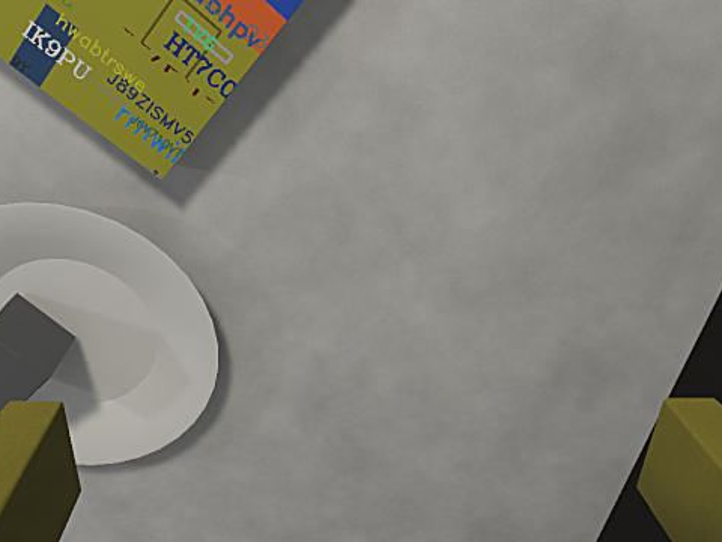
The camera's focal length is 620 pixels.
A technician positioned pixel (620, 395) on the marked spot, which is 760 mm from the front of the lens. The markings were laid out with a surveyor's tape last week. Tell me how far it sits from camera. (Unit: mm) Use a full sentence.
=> Along the camera's viewing axis, pixel (620, 395) is 760 mm out.
